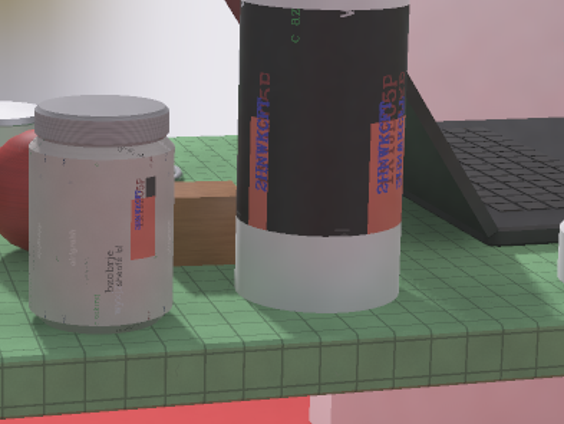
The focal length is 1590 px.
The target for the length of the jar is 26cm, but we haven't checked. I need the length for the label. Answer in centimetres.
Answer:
12
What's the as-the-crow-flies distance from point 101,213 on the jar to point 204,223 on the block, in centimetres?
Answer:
15
